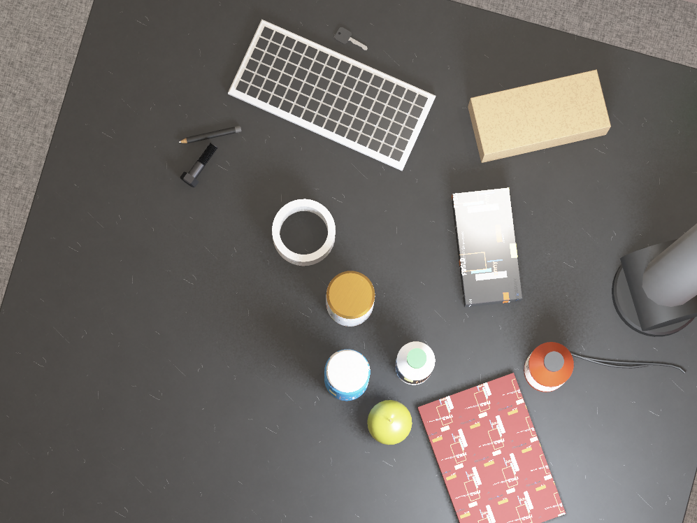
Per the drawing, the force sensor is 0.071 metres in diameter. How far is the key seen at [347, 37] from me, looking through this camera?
roughly 4.01 metres

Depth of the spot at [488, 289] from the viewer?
roughly 3.92 metres

